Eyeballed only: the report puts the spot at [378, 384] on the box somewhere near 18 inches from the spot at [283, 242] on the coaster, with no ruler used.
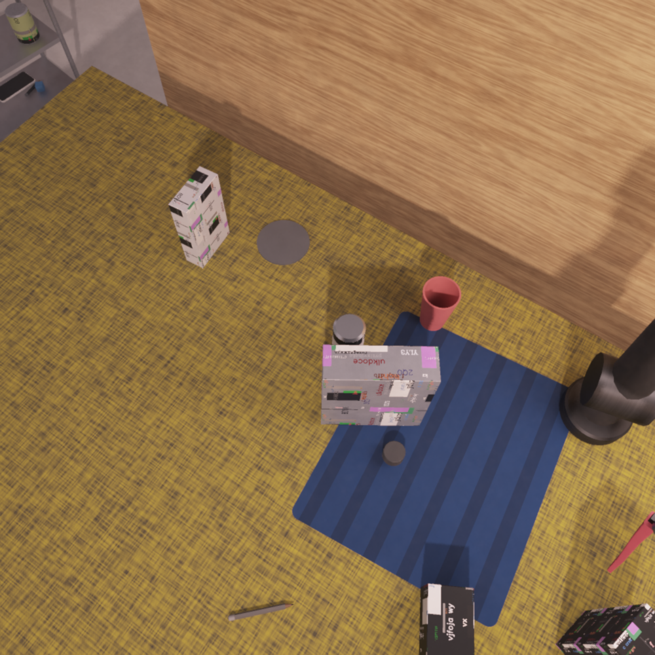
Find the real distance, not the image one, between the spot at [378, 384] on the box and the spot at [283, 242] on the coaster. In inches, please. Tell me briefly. Approximately 17.6 inches.
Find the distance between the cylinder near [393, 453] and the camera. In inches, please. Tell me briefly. Somewhere near 40.6 inches.
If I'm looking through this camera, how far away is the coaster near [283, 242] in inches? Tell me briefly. About 48.8 inches from the camera.
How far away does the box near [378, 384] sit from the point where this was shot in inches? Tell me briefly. 35.7 inches, roughly.
